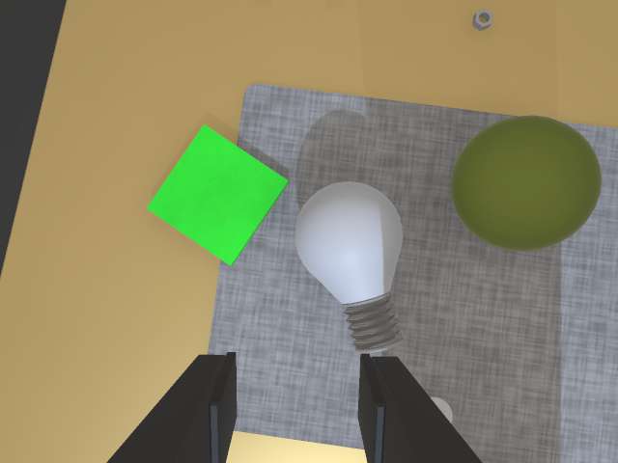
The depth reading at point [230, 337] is 25 cm.
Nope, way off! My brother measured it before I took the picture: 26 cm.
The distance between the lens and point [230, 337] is 26 cm.
